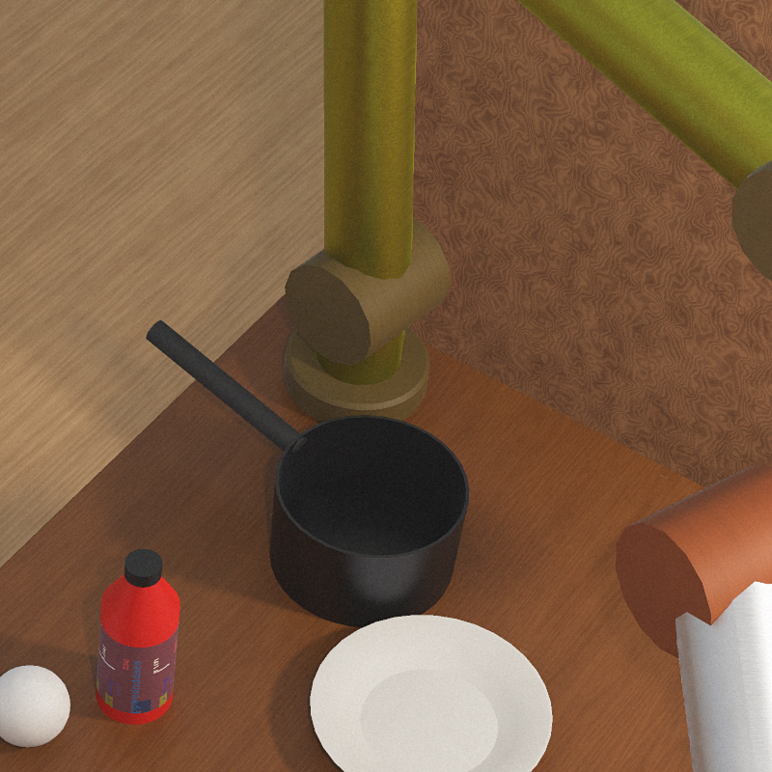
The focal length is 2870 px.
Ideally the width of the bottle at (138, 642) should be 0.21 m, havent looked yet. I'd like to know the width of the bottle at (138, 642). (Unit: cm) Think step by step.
Depth ~ 233.6 cm
Endpoints: (99, 633), (176, 639)
Size in the image = sqrt((176 - 99)**2 + (639 - 633)**2) = 77 px
Real size = depth * size in the image / focal length = 233.6 * 77 / 2870 = 6.3 cm
